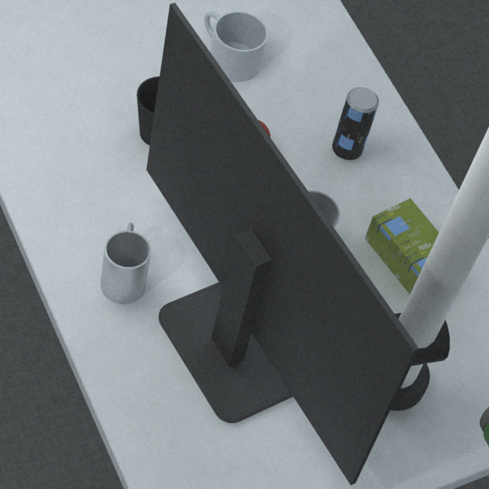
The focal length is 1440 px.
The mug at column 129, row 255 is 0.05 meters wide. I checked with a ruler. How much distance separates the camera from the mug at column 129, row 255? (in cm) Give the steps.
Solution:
Actual size = 5.0 cm (your figure)
Edges: (103, 261), (148, 266)
Apparent size = √((148 - 103)² + (266 - 261)²) = 45 px
Distance = focal length × actual size / apparent size = 1440 × 5.0 / 45 = 160.0 cm
